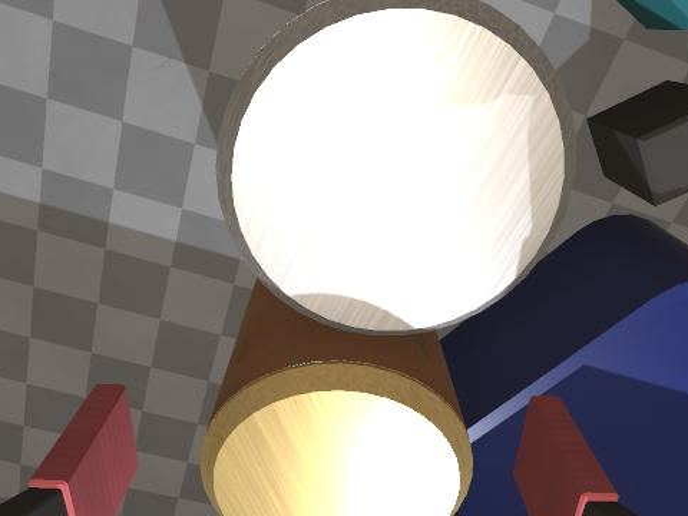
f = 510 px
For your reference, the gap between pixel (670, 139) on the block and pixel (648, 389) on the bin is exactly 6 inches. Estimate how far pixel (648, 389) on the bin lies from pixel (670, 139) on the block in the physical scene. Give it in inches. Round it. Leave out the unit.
6
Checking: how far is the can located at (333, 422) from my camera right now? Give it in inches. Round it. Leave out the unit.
5
